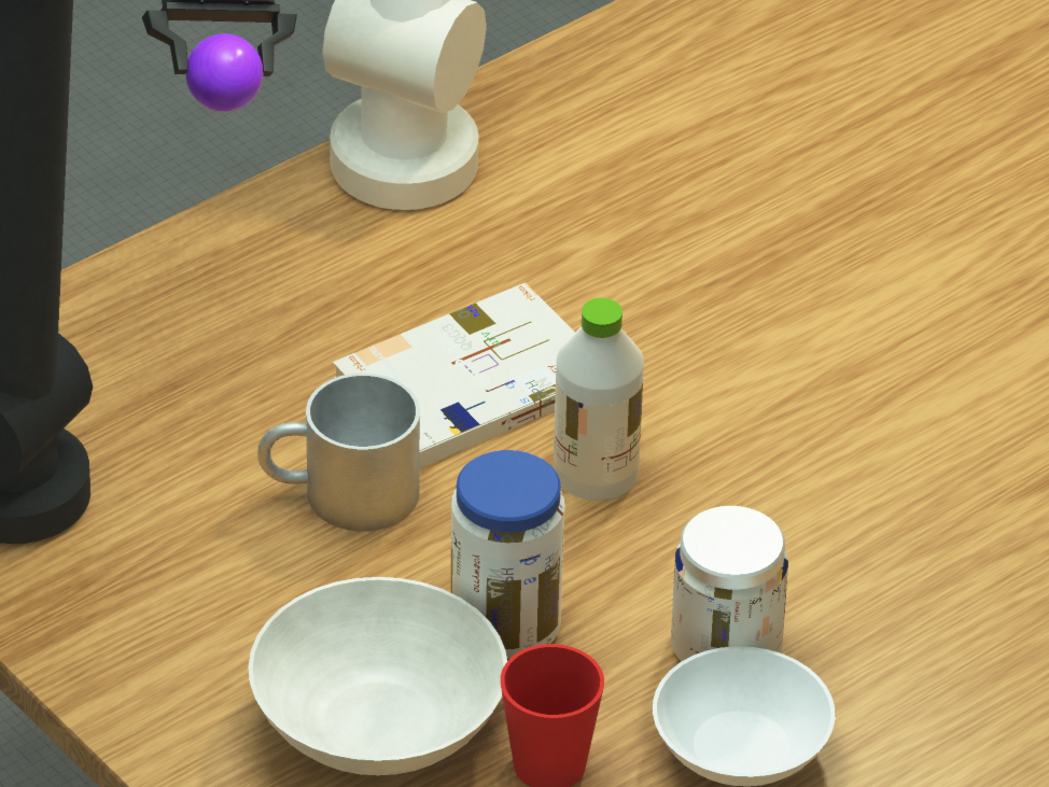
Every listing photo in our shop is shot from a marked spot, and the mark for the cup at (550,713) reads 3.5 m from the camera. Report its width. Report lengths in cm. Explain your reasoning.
Depth ≈ 350.0 cm (given)
Edge pixels: (504, 706), (593, 726)
Size in the image = √((593 - 504)² + (726 - 706)²) = 91 px
Focal length ≈ 5100 px
Actual size = depth × size in the image / focal length = 350.0 × 91 / 5100 = 6.2 cm
